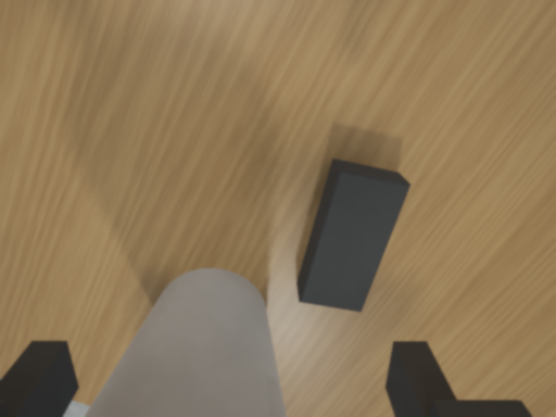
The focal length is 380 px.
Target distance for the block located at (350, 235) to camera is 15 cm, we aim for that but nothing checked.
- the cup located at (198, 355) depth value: 13.5 cm
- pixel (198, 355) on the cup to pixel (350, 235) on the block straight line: 8.3 cm
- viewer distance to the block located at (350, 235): 17.4 cm
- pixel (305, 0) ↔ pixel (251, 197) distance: 8.7 cm
